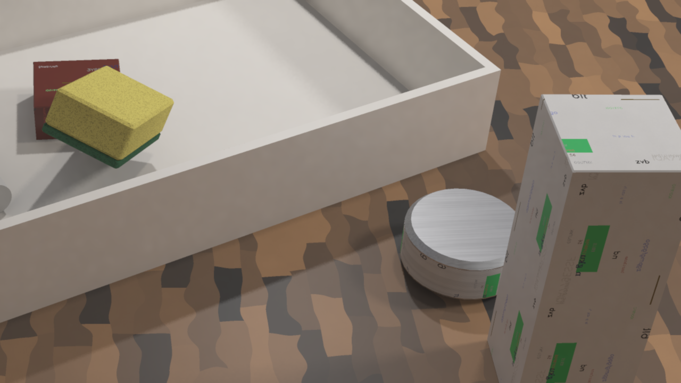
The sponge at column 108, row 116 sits 840 millimetres from the camera.
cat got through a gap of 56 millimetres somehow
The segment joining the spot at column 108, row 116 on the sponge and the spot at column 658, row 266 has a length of 371 millimetres.
